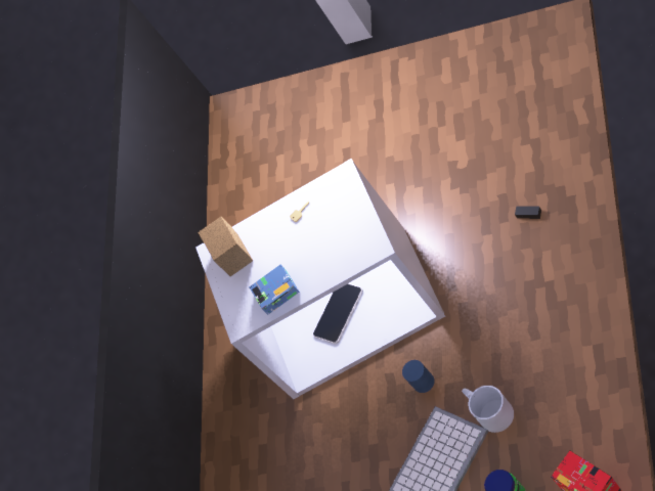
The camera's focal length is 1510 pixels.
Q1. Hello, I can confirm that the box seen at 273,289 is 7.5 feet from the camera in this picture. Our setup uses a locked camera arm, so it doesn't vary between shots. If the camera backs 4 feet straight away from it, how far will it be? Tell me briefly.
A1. Going by the figure you gave, it's 11.5 feet.

